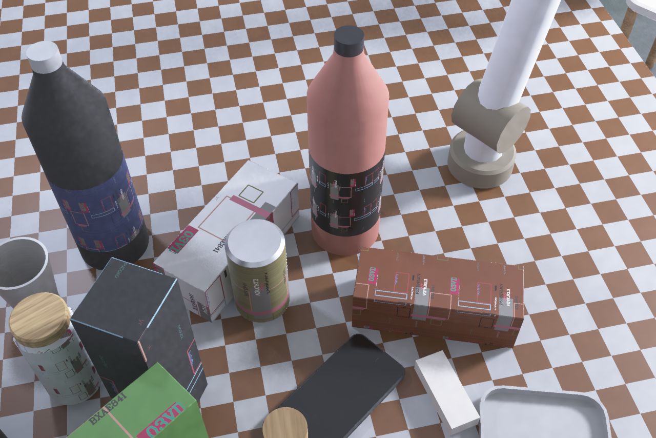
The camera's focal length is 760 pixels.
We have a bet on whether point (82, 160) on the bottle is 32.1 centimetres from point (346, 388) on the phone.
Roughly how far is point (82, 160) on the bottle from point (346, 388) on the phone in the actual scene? 37.6 centimetres.
